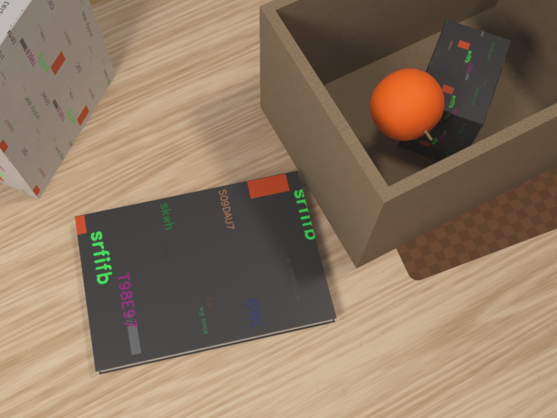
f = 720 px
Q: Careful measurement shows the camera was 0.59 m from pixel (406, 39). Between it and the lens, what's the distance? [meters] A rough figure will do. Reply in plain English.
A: That's 0.59 m.
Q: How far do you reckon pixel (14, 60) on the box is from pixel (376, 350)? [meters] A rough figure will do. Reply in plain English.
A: 0.31 m
